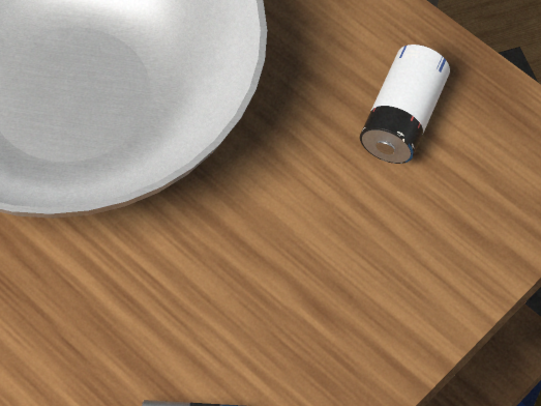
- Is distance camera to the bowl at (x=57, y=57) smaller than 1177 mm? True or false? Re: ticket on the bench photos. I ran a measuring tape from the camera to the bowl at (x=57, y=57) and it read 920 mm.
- True
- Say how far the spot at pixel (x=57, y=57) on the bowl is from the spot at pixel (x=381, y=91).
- 193 mm
